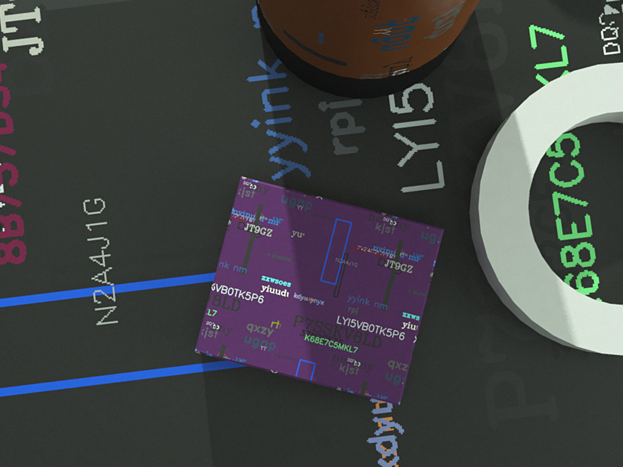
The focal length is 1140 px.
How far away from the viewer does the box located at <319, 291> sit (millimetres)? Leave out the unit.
440
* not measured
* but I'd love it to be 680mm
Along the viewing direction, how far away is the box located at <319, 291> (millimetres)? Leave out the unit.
440
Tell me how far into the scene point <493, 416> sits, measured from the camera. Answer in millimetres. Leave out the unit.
465
